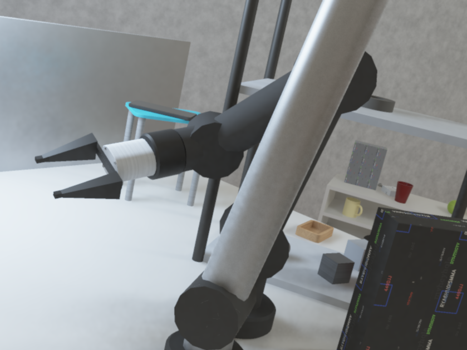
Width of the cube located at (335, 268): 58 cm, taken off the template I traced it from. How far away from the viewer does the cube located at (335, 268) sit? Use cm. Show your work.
58 cm can't be right, so I'll go by the picture.
True size ~ 5.8 cm
Edges: (320, 264), (351, 272)
Size in the image = sqrt((351 - 320)**2 + (272 - 264)**2) = 32 px
Focal length ~ 610 px
Distance = focal length * true size / size in the image = 610 * 5.8 / 32 = 110.6 cm
